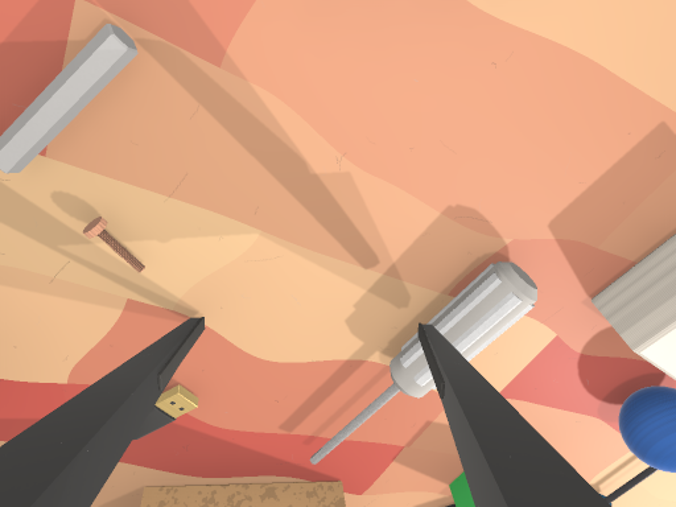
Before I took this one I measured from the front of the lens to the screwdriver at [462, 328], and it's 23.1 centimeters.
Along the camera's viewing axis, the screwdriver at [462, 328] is 23.1 centimeters out.
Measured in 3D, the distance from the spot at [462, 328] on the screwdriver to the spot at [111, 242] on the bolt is 16.3 centimeters.
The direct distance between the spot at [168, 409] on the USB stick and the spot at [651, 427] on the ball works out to 28.9 centimeters.
